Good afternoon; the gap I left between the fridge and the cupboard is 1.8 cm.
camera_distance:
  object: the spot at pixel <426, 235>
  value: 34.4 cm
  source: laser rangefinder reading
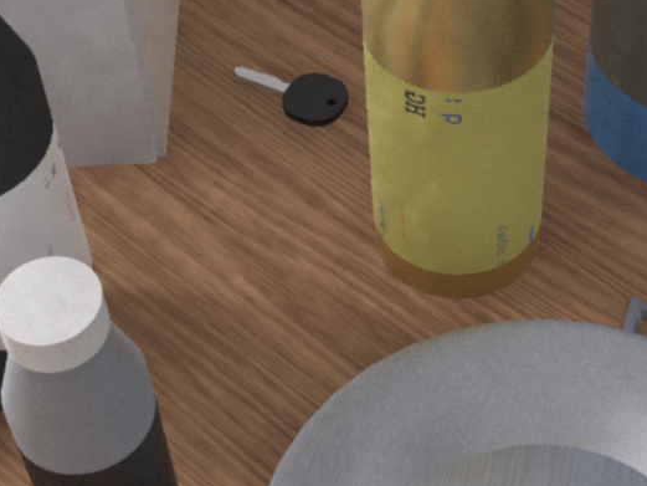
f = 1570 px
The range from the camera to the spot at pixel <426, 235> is 34.4 cm.
